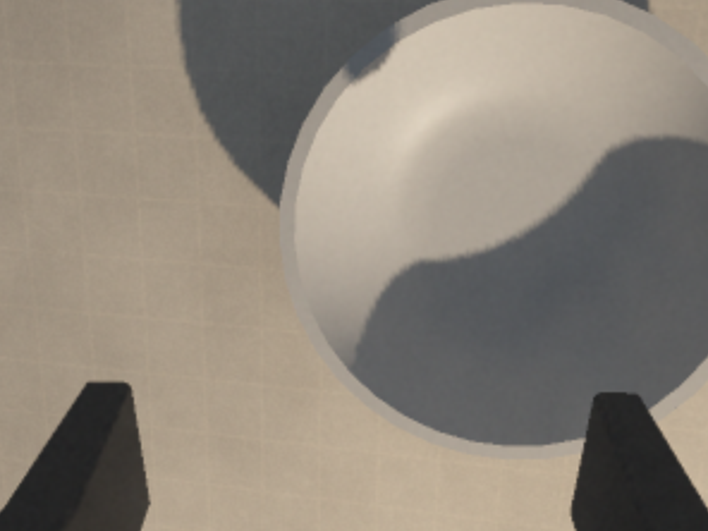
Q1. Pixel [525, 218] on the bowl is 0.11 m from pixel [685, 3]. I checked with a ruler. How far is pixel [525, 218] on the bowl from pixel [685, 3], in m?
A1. 0.11 m

